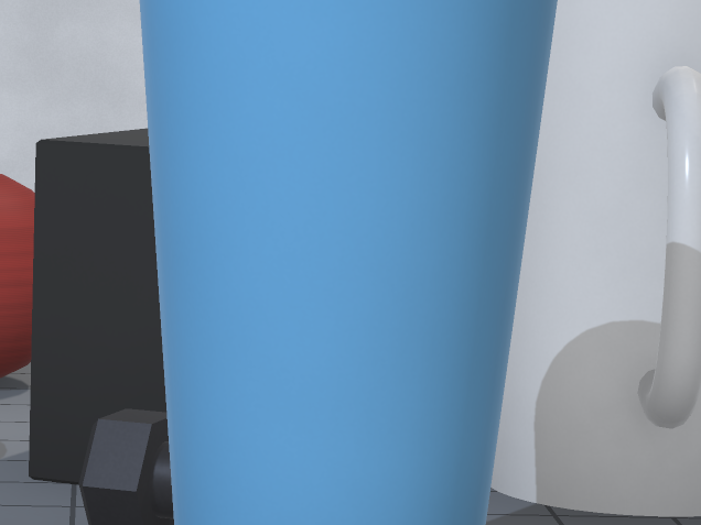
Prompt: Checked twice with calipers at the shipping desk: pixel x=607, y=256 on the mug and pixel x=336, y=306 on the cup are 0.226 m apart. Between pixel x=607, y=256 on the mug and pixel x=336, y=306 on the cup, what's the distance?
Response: 0.226 m.

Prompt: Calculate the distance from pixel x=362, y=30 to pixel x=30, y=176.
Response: 1.037 m.

